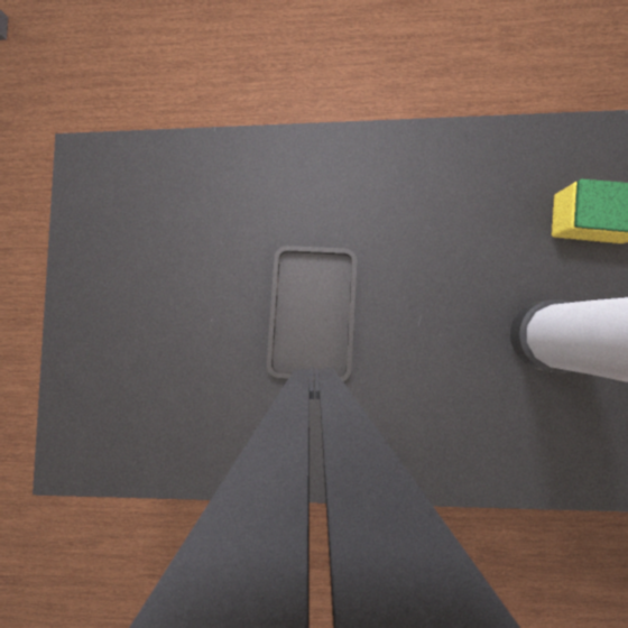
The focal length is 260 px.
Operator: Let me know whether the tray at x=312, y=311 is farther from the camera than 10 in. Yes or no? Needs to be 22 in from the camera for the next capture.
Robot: yes
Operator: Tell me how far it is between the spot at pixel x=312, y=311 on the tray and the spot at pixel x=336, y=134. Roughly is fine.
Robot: approximately 10 in
